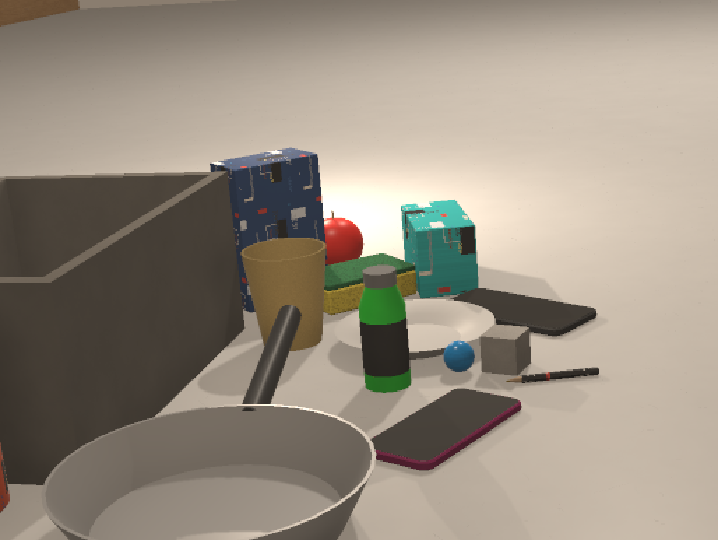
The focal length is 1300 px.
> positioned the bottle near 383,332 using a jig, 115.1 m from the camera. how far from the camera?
About 115.1cm, going by the photo. Is 115.1 m a typo?
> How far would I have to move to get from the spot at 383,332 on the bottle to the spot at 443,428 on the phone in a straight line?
around 12.8cm
